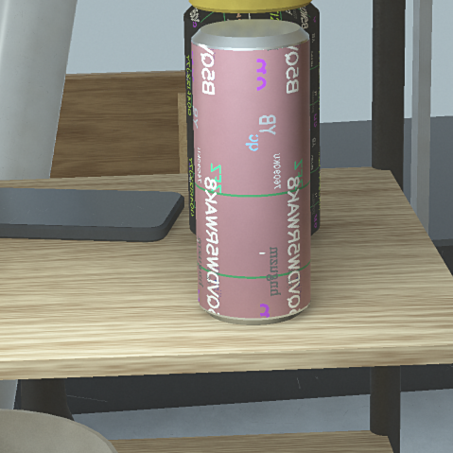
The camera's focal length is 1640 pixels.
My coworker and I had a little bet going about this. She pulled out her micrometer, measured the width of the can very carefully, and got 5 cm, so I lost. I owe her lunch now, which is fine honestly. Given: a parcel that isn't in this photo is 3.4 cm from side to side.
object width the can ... 5 cm
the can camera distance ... 70.1 cm
